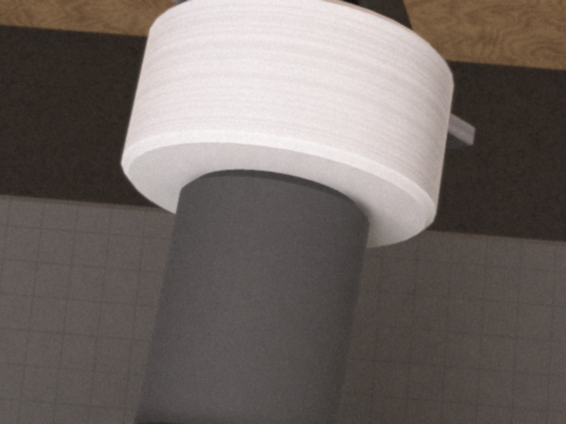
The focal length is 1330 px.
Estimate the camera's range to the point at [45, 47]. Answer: It's 131.2 centimetres away.
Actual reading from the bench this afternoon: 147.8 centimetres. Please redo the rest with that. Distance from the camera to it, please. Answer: 147.8 centimetres from the camera.
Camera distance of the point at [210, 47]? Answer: The depth is 35.1 centimetres.
